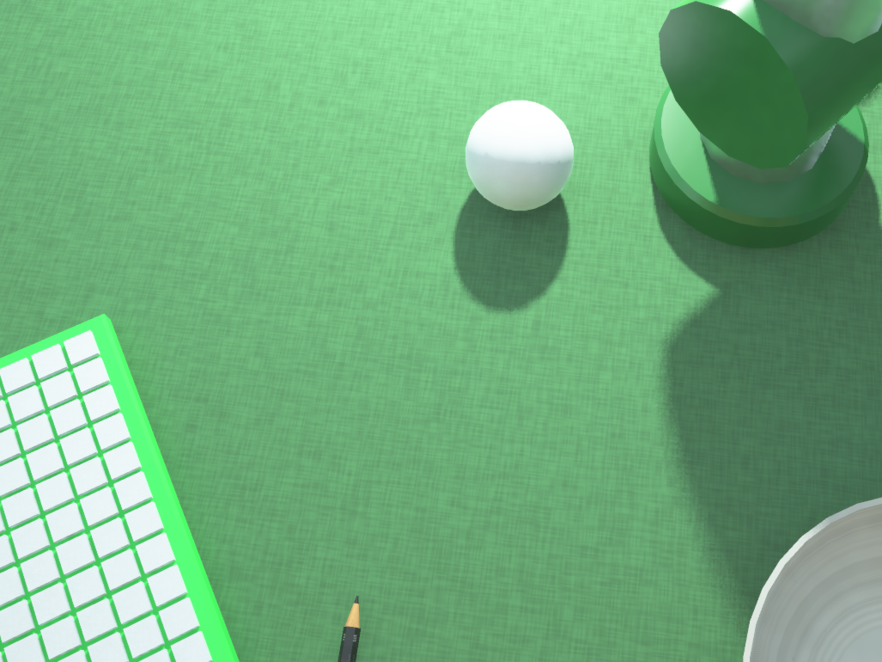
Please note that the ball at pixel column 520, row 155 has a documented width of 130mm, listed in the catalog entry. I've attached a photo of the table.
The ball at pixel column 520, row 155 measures 130mm across.
